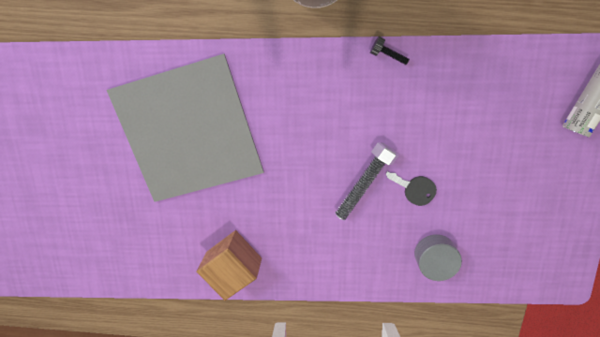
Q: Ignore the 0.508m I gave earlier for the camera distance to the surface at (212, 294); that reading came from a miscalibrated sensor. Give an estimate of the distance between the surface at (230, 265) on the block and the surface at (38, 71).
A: 0.231m
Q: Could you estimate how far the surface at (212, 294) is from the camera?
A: 0.406m
